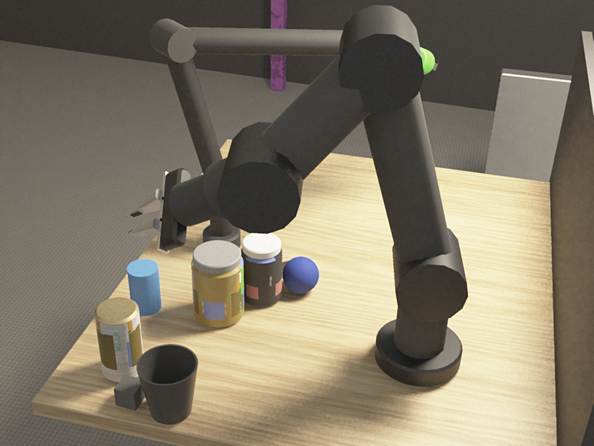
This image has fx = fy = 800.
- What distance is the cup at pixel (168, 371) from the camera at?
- ~121.1 centimetres.
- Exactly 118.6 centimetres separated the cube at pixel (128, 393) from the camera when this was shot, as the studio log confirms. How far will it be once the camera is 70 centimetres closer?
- 48.6 centimetres.
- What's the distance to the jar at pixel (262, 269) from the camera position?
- ~137 centimetres.
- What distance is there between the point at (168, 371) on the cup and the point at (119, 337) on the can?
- ~8.9 centimetres.
